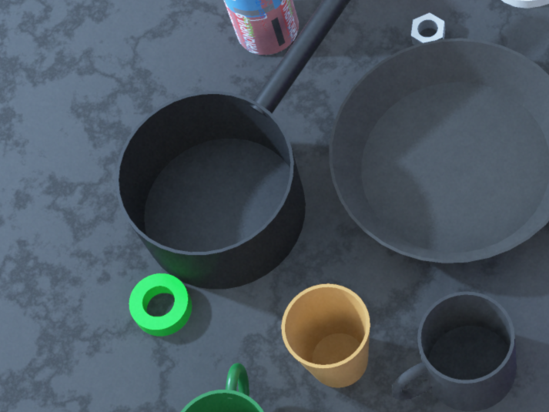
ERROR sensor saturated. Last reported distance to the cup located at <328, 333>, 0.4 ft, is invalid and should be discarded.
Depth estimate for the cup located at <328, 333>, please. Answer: 4.8 ft.
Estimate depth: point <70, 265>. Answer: Its depth is about 5.1 ft.
